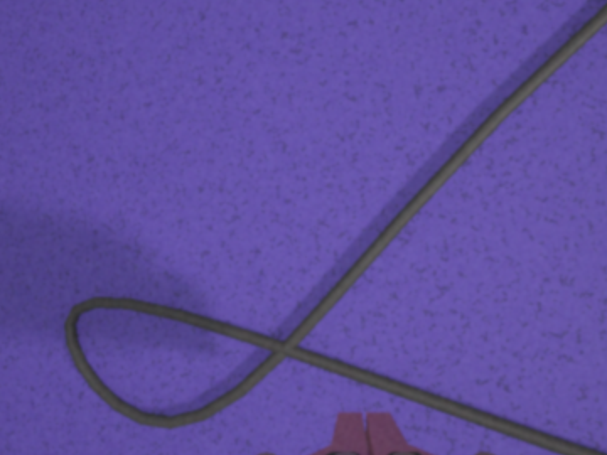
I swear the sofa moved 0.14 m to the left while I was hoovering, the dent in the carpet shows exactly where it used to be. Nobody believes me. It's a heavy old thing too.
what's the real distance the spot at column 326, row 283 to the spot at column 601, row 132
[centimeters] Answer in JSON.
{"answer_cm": 9.4}
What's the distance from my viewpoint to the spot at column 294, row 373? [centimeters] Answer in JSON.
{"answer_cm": 17.2}
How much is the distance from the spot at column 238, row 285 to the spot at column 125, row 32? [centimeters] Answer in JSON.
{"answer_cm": 11}
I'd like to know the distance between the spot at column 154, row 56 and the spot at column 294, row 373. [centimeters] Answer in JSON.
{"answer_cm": 12.8}
